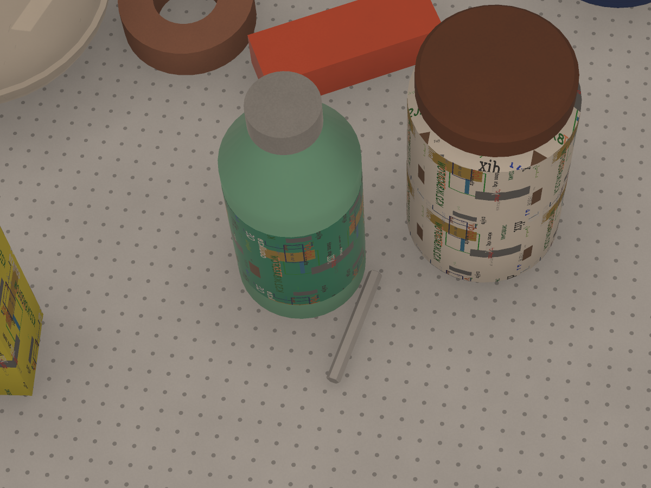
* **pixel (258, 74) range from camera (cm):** 76
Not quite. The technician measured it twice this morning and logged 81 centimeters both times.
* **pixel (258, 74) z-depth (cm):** 81
